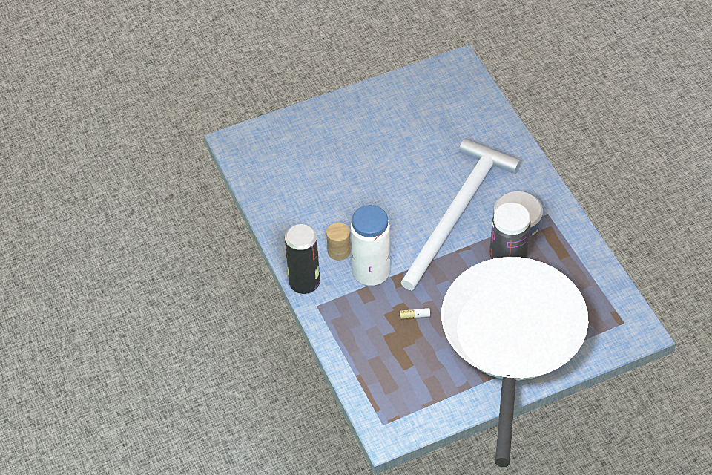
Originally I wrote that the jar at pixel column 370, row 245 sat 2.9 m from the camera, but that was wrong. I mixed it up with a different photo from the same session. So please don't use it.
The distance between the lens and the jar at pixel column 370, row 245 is 2.52 m.
